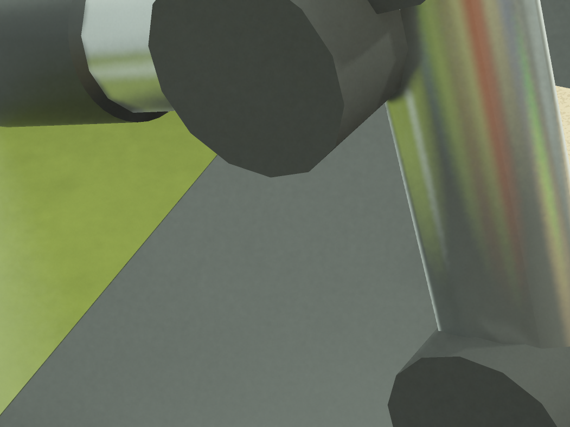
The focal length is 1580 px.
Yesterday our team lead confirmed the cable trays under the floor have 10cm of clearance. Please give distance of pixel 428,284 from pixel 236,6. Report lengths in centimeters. Approximately 11.6 cm
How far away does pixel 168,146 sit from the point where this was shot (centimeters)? Approximately 206.6 cm
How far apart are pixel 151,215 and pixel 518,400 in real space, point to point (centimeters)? Approximately 151.6 cm
